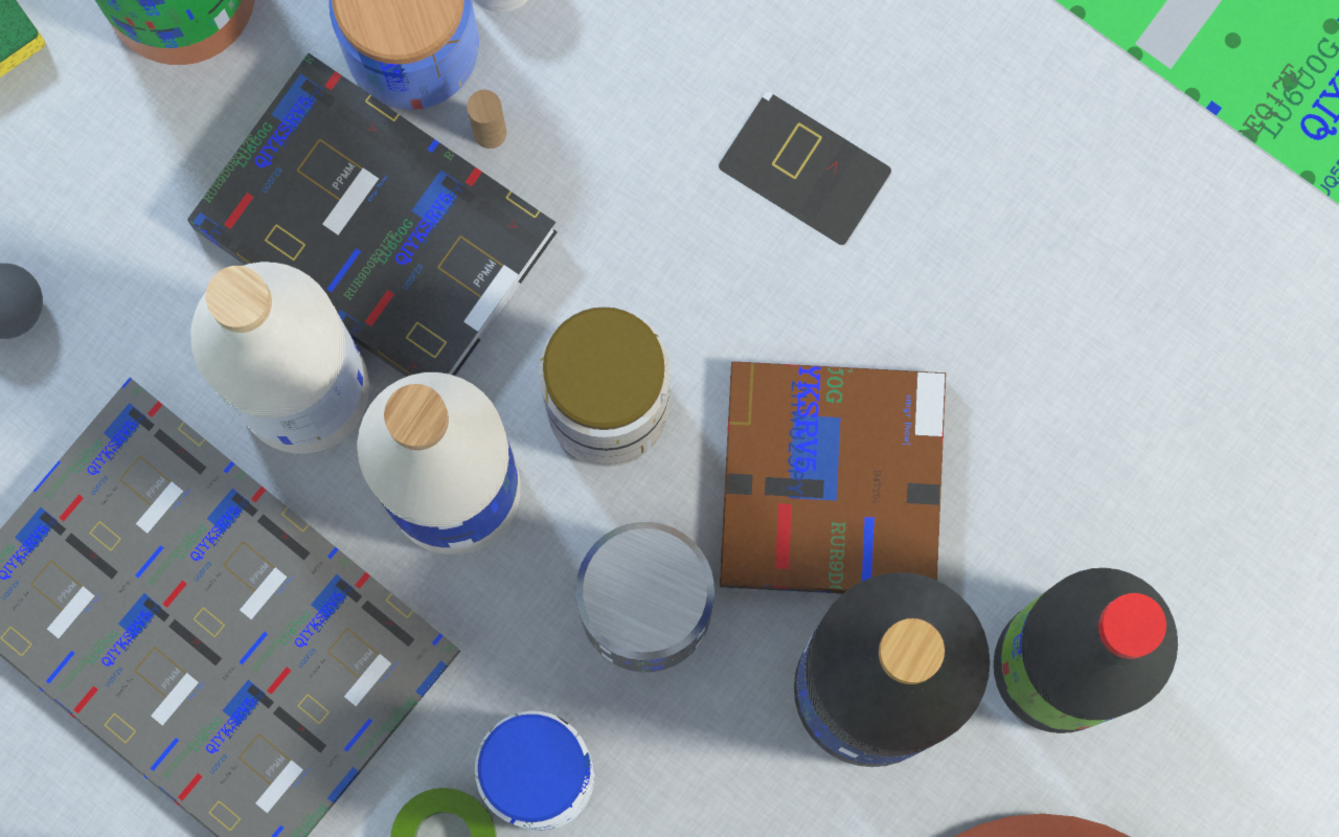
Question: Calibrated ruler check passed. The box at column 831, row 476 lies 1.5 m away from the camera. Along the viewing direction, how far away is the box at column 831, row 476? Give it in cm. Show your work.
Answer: Depth ≈ 150.0 cm (from the question)
Answer: 150.0 cm
